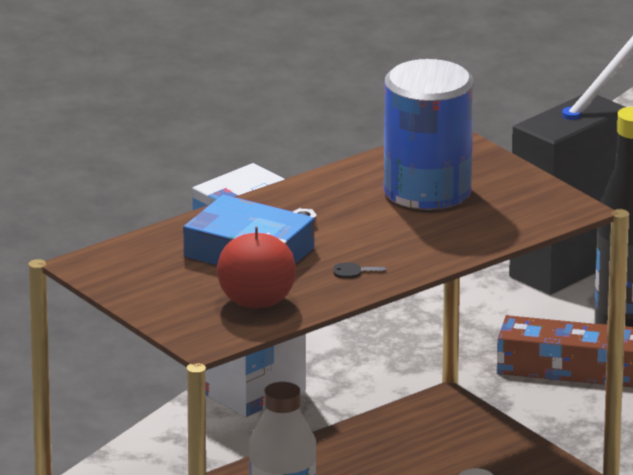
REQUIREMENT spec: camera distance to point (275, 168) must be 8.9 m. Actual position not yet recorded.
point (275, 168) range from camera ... 6.41 m.
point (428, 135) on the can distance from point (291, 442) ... 0.28 m.
